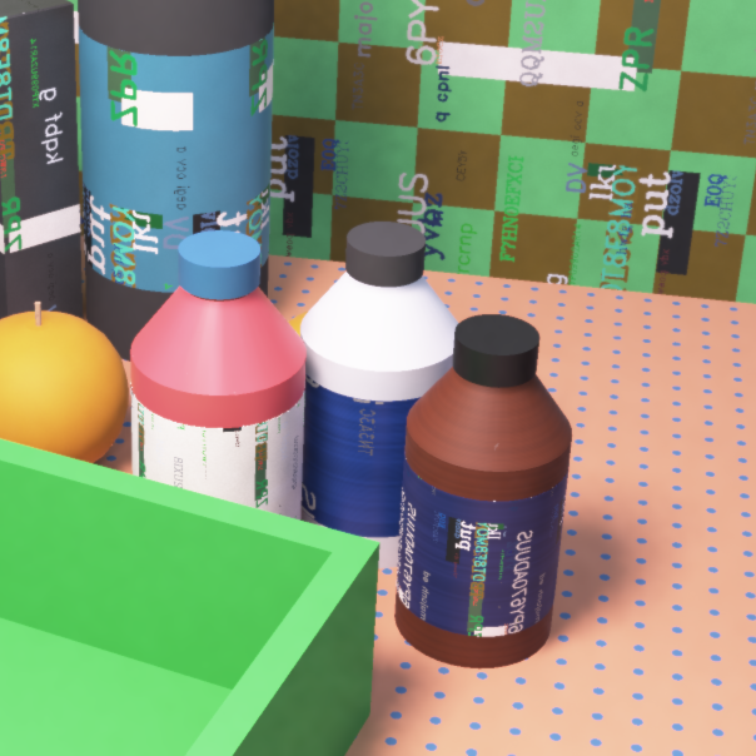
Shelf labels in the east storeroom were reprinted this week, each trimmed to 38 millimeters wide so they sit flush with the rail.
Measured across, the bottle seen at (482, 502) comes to 58 millimeters.
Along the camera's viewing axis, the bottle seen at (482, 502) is 679 millimeters out.
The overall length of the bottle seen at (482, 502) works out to 133 millimeters.
